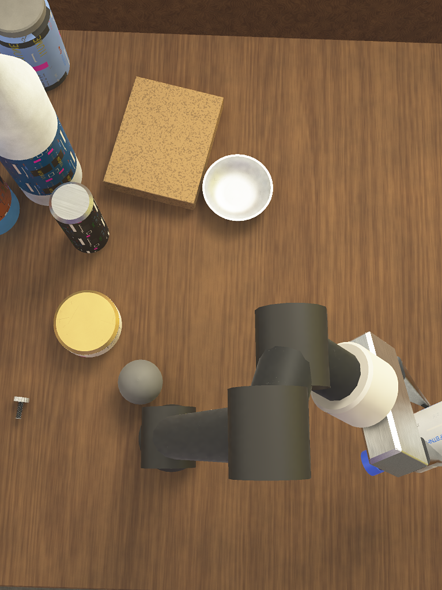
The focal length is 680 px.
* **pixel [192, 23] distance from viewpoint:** 1427 millimeters
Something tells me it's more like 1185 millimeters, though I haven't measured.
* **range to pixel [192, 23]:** 1427 millimeters
